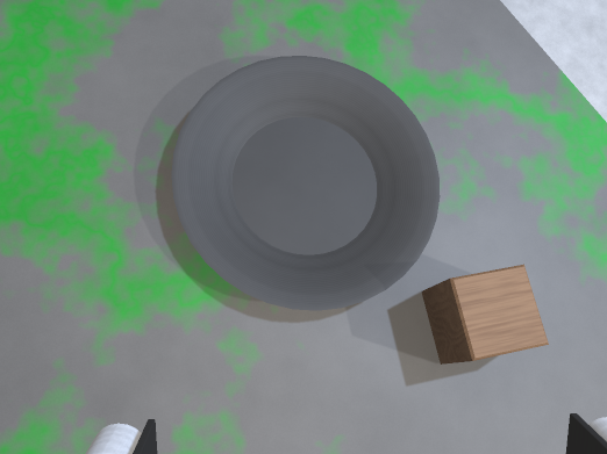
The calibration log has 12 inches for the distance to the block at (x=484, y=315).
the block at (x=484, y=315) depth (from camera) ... 12 inches
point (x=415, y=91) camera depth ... 15.4 inches
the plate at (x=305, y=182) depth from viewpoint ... 14 inches
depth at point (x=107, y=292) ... 12.6 inches
